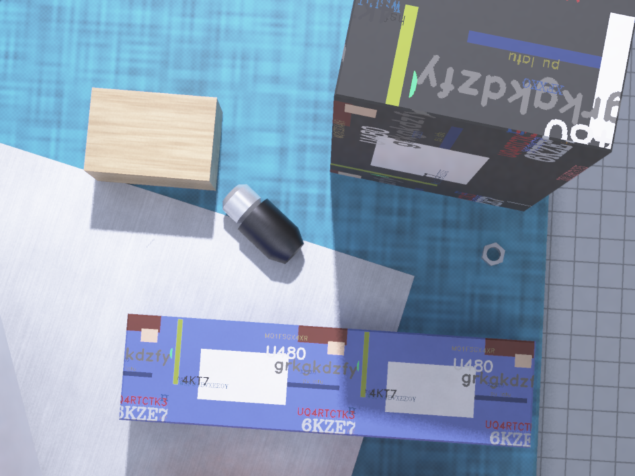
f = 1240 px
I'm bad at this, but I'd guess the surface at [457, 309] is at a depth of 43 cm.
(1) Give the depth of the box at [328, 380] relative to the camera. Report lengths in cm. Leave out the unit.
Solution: 53.6
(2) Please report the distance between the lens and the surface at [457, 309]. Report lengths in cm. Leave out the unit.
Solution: 57.7
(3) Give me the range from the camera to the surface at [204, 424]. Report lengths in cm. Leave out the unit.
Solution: 53.4
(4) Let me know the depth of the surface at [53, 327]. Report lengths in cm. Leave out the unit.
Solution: 57.6
